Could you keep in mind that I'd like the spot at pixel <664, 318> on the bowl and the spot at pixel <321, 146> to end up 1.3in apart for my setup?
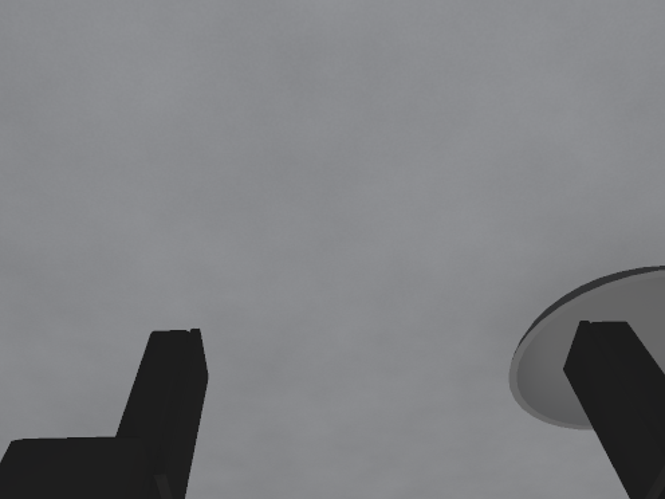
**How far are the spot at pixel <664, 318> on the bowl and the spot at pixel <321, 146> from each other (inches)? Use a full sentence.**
From the spot at pixel <664, 318> on the bowl to the spot at pixel <321, 146> it is 5.9in.

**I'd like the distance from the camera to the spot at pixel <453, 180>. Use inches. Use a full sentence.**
The camera sees the spot at pixel <453, 180> at a depth of 6.7in.

